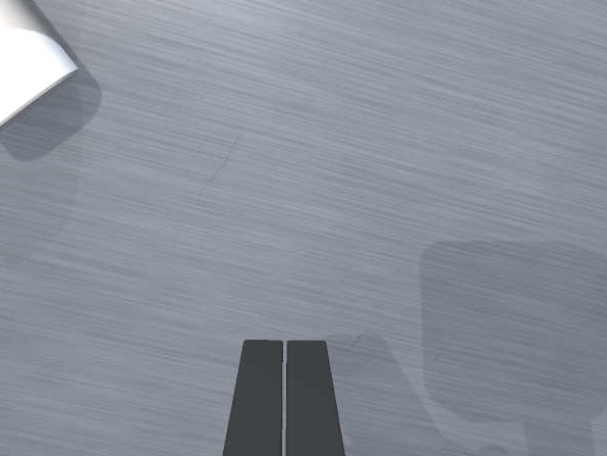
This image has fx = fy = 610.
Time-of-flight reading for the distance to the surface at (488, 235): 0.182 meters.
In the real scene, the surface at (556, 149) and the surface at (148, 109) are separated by 0.114 meters, point to point.
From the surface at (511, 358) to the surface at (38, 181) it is 0.156 meters.
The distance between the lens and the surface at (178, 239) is 0.179 meters.
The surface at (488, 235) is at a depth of 0.182 meters.
